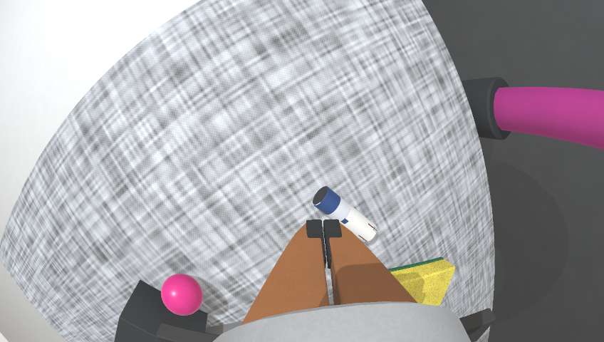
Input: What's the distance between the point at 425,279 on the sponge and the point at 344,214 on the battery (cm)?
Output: roughly 15.1 cm
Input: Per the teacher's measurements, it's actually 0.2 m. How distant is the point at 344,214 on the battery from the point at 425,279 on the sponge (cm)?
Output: 20 cm
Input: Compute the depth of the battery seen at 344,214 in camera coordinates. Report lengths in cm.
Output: roughly 26.9 cm
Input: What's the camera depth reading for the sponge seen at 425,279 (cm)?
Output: roughly 31.3 cm
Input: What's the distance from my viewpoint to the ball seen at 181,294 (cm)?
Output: roughly 22.4 cm
